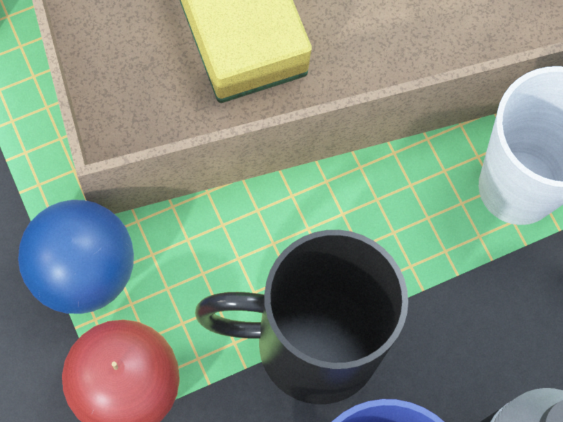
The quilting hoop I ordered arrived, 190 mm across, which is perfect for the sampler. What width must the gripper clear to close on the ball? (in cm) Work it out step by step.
Distance ~ 63.6 cm
Edges: (35, 216), (116, 296)
Apparent span = sqrt((116 - 35)**2 + (296 - 216)**2) = 114 px
Focal length ~ 1120 px
Real span = distance * apparent span / focal length = 63.6 * 114 / 1120 = 6.5 cm
